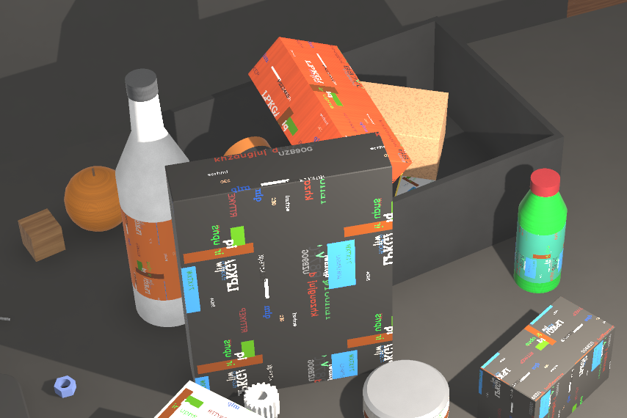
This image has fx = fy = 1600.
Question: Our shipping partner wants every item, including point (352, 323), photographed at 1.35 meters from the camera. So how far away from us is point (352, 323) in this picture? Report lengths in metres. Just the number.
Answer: 1.57

